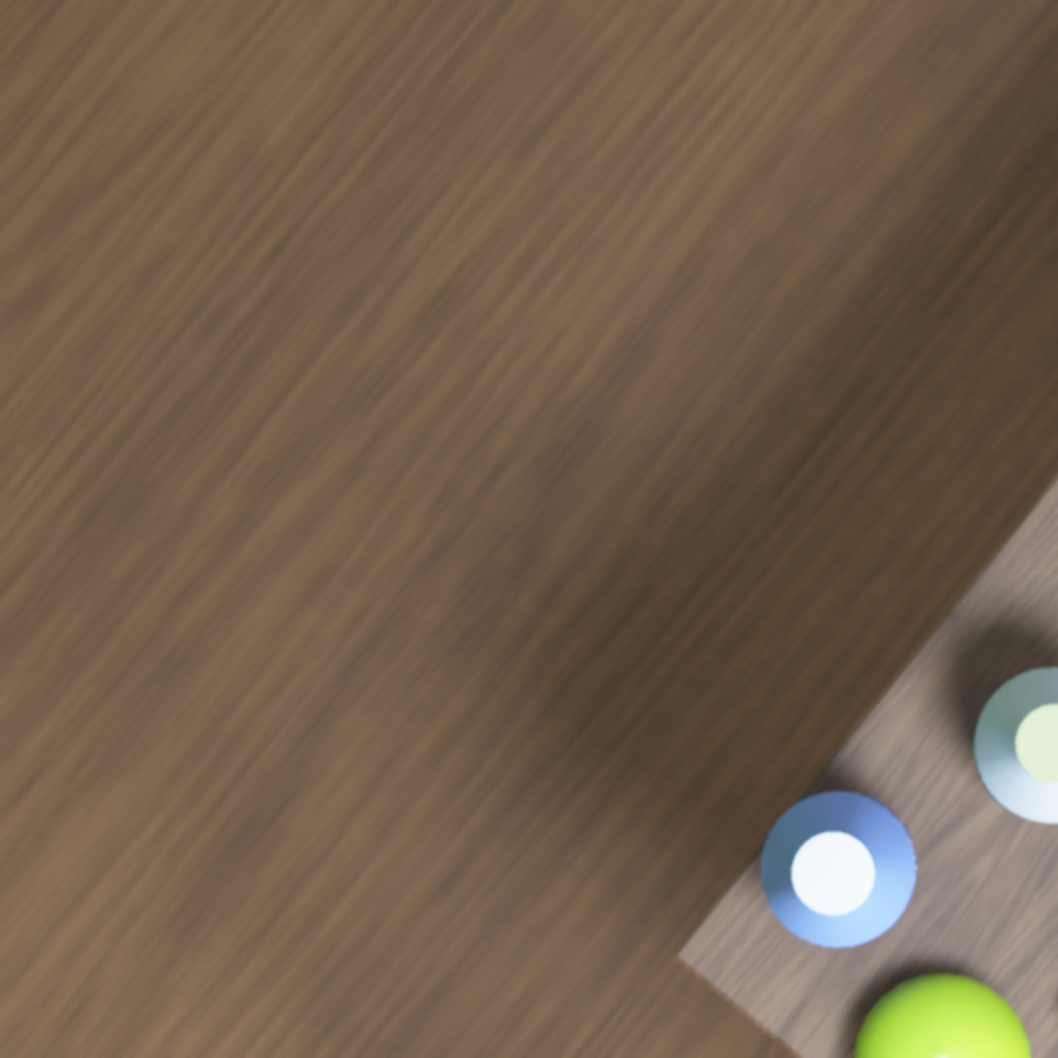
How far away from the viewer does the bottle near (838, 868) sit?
1.89 meters
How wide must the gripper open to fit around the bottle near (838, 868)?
0.06 meters
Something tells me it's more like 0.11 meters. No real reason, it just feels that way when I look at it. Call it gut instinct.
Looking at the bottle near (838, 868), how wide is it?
0.06 meters
